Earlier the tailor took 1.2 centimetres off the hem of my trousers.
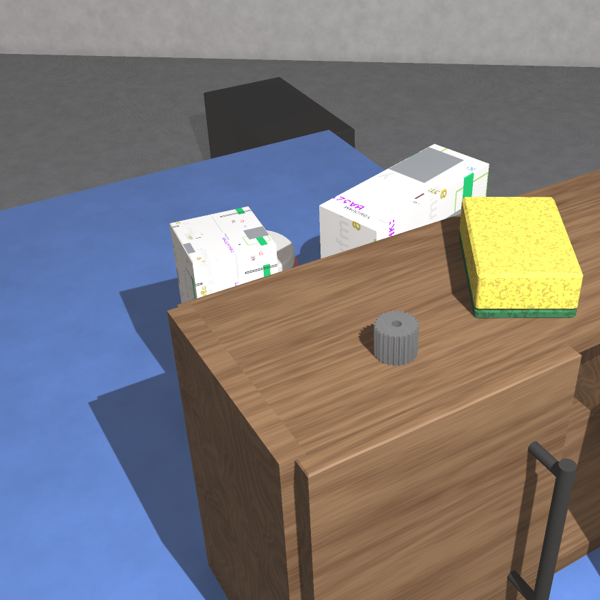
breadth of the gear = 2.5 centimetres.
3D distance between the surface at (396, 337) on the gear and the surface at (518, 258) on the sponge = 10.3 centimetres.
